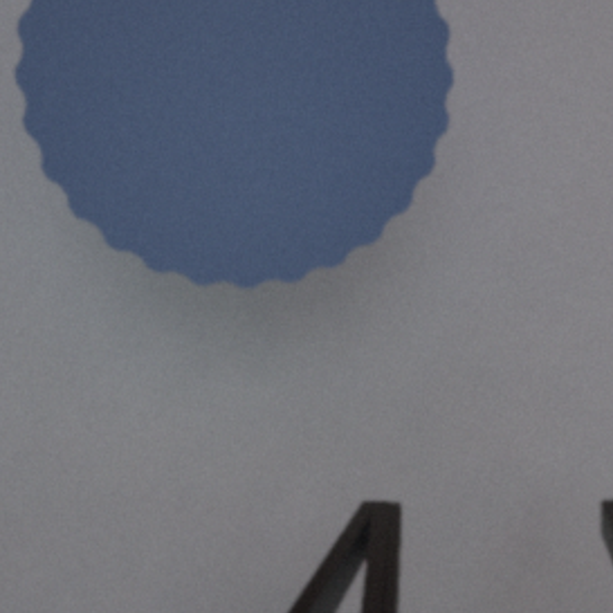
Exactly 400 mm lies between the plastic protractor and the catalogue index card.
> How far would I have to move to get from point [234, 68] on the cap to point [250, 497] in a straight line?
Somewhere around 73 mm.
